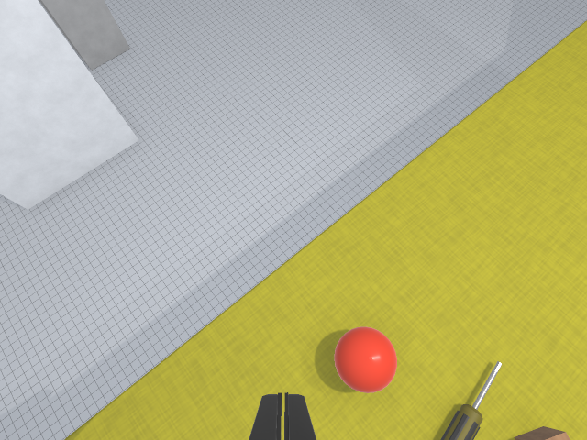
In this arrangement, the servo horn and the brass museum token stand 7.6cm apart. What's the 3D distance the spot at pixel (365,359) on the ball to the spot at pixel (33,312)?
about 133.4cm
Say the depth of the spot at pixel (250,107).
about 152.5cm
